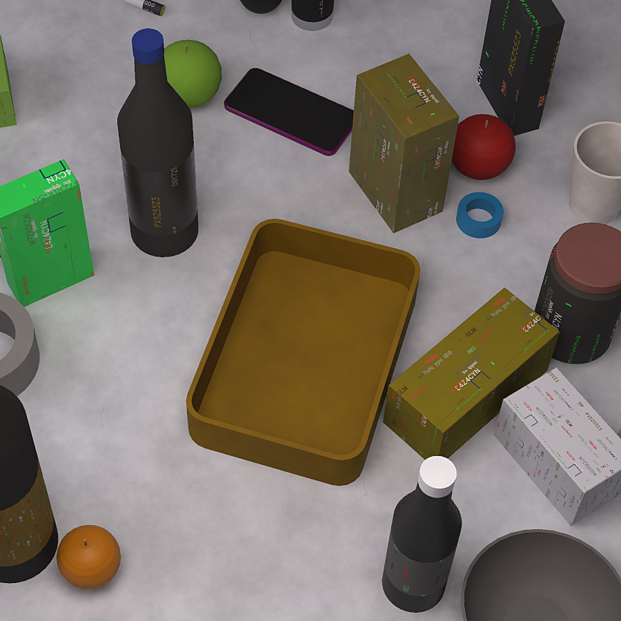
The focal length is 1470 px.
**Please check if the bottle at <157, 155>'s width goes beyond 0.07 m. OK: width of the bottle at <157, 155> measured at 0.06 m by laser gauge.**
no

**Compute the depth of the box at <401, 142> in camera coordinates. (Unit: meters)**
1.21 m

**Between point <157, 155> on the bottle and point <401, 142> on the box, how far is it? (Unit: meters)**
0.2 m

